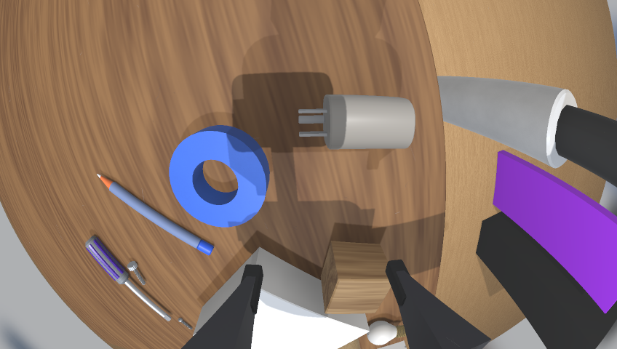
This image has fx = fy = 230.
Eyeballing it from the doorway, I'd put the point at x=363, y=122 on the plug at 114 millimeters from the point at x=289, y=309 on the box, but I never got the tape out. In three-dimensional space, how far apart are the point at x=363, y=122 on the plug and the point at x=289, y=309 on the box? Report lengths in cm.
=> In the real scene, the point at x=363, y=122 on the plug and the point at x=289, y=309 on the box are separated by 14.3 centimeters, point to point.
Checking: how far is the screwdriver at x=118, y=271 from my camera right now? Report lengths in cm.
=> The screwdriver at x=118, y=271 has a depth from the camera of 18.2 centimeters.
